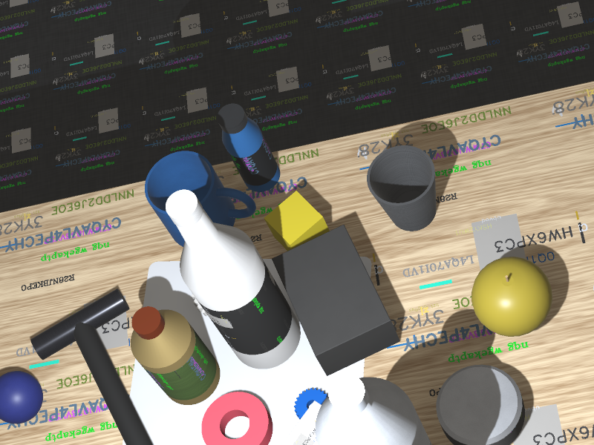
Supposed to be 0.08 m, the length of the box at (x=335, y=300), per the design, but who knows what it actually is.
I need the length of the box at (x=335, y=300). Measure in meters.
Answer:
0.14 m
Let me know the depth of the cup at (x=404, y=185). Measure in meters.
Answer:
1.6 m
